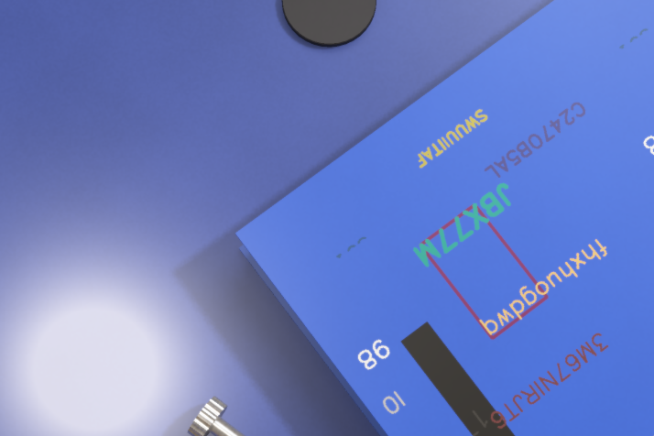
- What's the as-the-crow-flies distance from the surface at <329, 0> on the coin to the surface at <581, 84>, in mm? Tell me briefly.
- About 60mm.
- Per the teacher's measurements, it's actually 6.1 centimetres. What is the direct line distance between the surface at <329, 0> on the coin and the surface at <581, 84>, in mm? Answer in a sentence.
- I get 61mm.
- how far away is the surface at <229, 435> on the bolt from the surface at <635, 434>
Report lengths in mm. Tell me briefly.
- Straight line: 85mm.
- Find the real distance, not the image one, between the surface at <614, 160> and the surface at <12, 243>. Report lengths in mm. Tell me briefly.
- 132mm
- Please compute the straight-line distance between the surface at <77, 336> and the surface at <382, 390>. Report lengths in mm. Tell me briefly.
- Straight line: 70mm.
